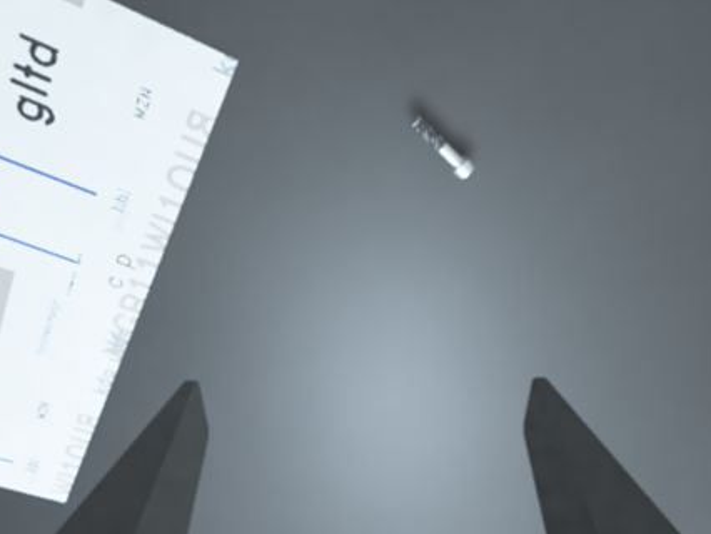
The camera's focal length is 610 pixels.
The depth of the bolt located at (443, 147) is 176 mm.
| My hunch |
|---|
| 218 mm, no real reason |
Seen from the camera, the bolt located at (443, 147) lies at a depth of 176 mm.
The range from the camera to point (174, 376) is 231 mm.
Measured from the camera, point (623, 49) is 166 mm away.
